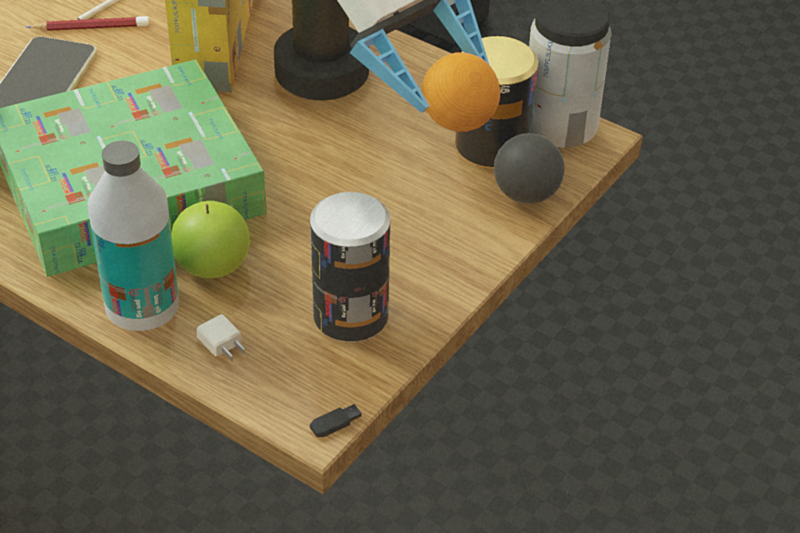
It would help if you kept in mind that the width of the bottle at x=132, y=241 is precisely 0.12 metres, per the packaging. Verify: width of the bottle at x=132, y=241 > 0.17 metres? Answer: No.
